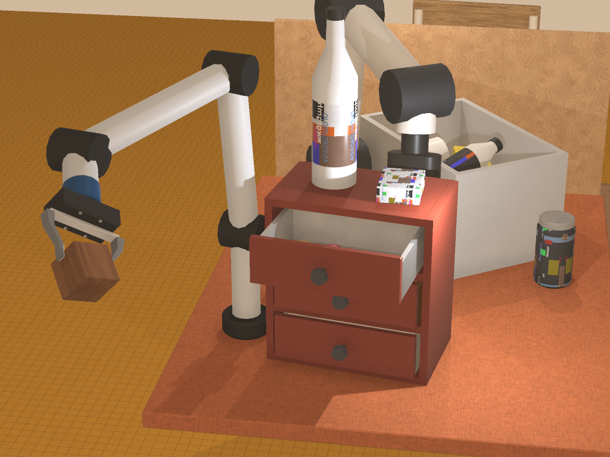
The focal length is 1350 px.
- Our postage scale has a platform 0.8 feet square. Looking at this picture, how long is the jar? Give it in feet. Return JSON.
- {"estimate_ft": 0.5}
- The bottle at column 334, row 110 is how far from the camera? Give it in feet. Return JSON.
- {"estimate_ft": 7.3}
